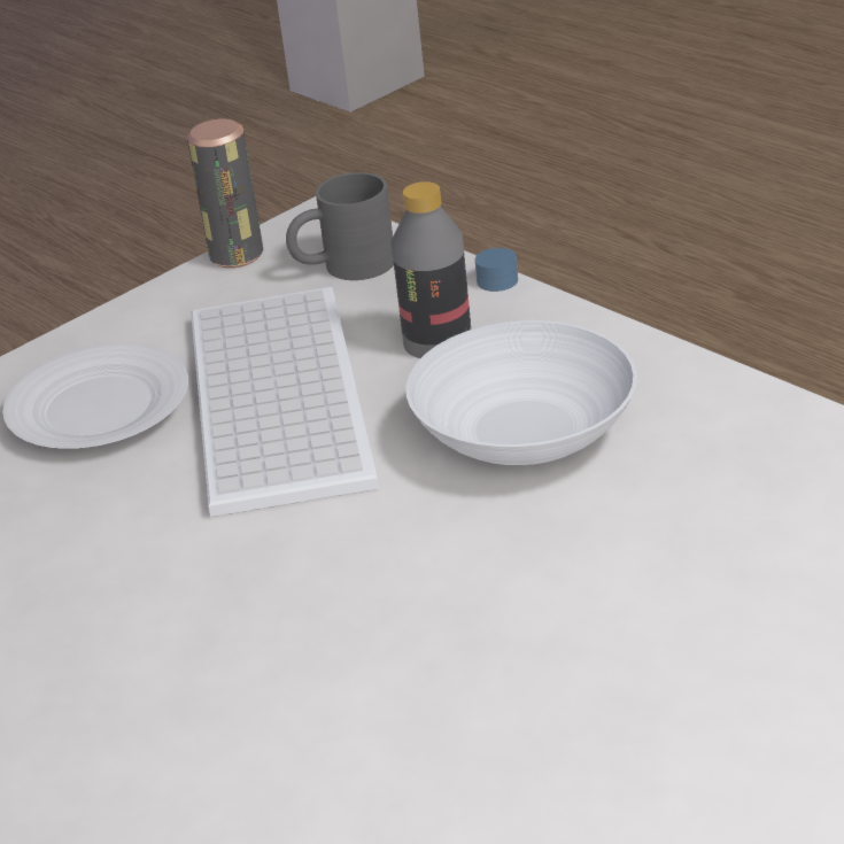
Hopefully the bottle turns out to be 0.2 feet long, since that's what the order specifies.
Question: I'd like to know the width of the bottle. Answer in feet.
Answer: Approx. 0.2 feet

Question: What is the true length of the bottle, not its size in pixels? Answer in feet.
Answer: Approx. 0.5 feet

